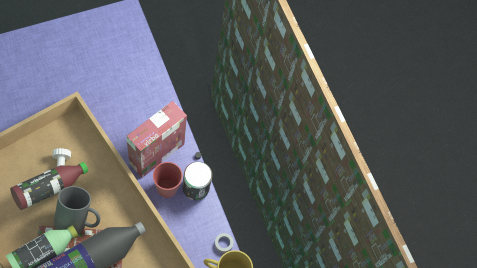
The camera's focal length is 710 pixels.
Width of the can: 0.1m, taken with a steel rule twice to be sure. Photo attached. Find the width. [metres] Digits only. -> 0.1
